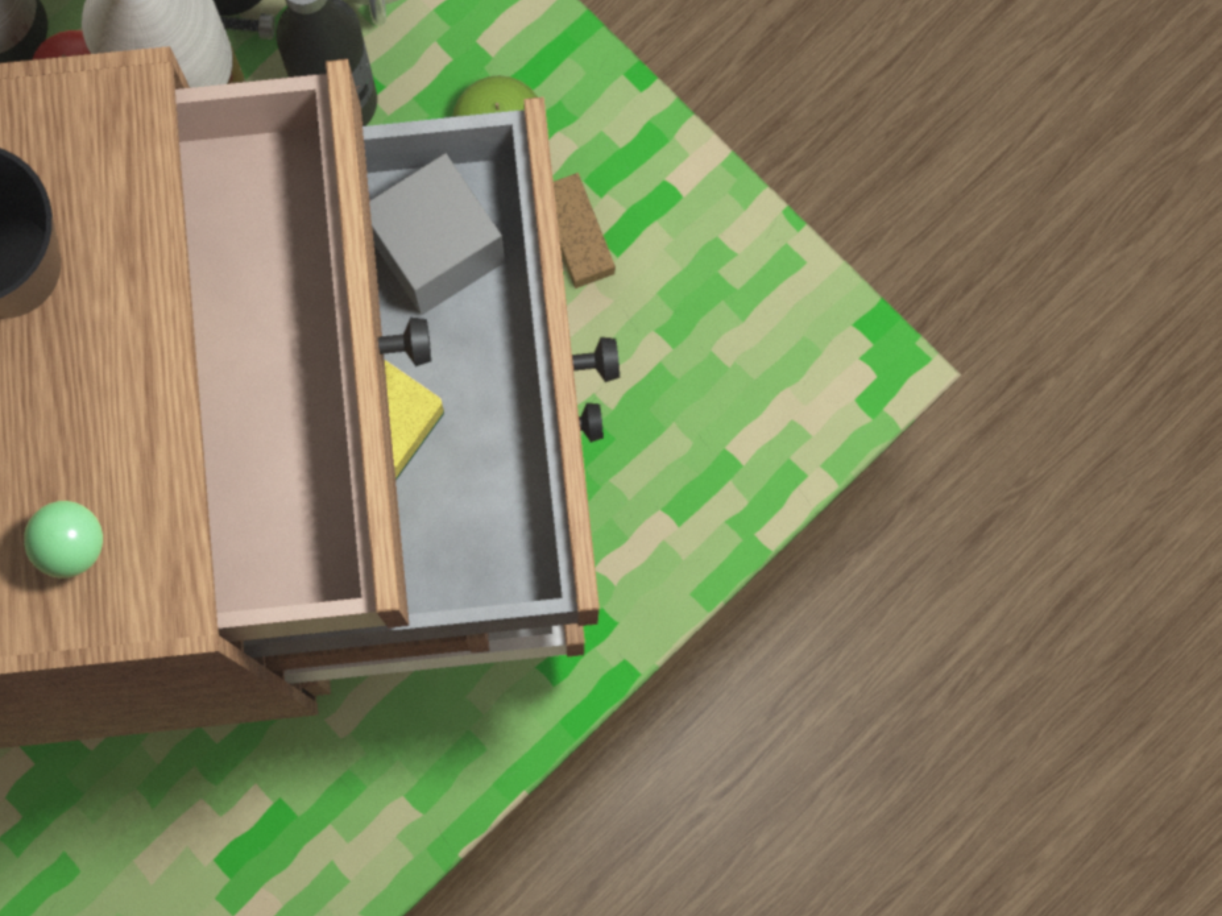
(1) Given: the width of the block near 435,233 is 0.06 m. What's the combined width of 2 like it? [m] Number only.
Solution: 0.12
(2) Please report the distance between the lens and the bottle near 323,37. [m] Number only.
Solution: 1.46
